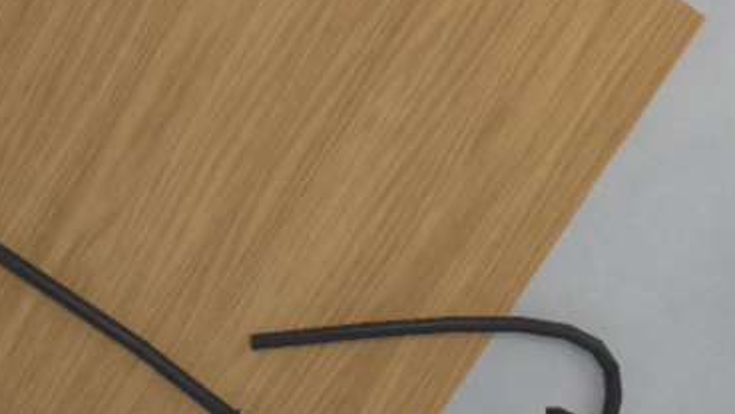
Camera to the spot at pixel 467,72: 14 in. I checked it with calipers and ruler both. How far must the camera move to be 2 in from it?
12 in

